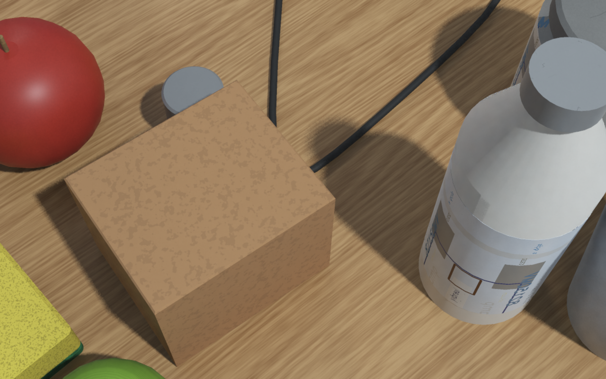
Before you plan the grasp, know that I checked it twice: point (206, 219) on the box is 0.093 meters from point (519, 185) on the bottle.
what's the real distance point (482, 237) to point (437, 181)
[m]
0.083 meters
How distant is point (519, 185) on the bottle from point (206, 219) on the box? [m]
0.093 meters
